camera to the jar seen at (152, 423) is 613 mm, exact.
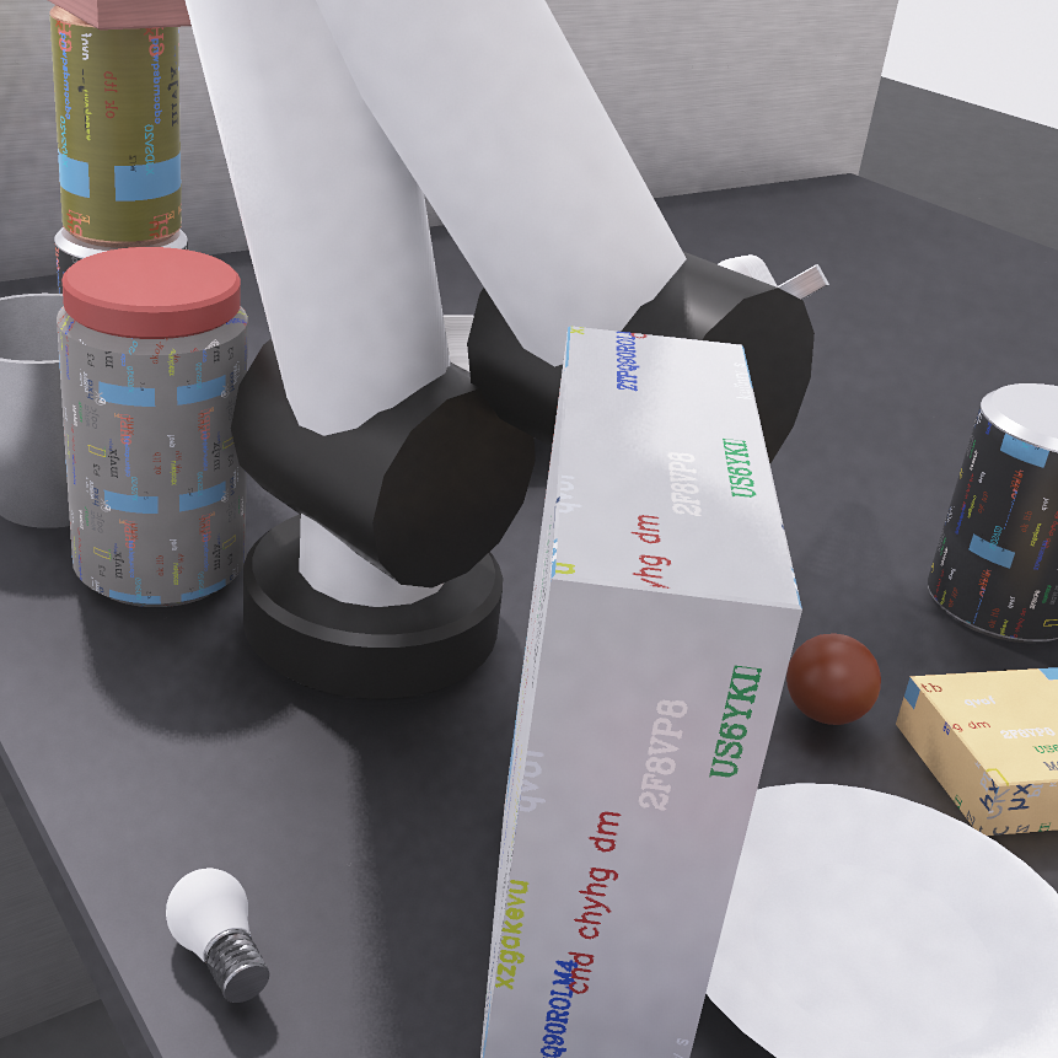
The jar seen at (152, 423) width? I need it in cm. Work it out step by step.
Depth ~ 61.3 cm (from the question)
Opposite edges: (64, 427), (230, 427)
Apparent size = 230 - 64 = 166 px
Focal length ~ 1370 px
Actual size = depth * apparent size / focal length = 61.3 * 166 / 1370 = 7.4 cm
